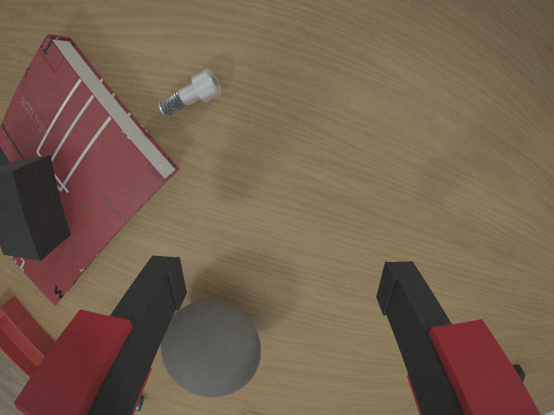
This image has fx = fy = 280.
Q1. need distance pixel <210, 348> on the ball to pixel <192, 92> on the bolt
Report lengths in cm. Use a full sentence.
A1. Pixel <210, 348> on the ball and pixel <192, 92> on the bolt are 13.4 cm apart.

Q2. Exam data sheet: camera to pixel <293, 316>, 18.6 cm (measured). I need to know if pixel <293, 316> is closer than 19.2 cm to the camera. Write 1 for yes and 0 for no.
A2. 1

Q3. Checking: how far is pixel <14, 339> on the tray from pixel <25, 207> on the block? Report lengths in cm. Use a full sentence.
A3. Going straight from pixel <14, 339> on the tray to pixel <25, 207> on the block covers 32.6 cm.

